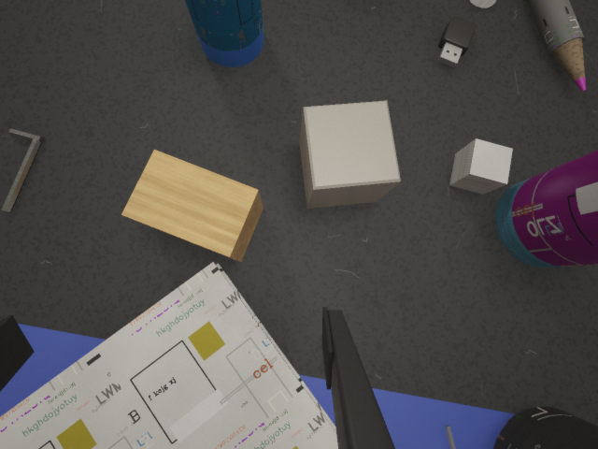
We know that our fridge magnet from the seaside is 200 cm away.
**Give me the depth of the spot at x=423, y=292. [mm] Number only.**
190

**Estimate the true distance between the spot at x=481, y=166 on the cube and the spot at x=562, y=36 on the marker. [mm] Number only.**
115

